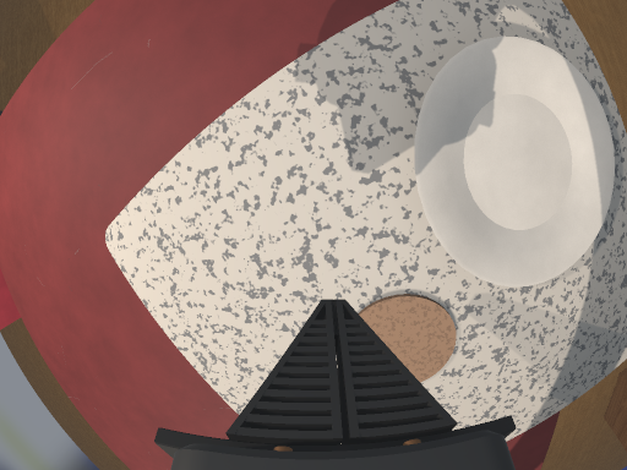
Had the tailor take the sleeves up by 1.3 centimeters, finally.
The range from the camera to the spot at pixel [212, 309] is 22.2 centimeters.
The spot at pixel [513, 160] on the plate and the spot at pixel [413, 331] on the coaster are 13.8 centimeters apart.
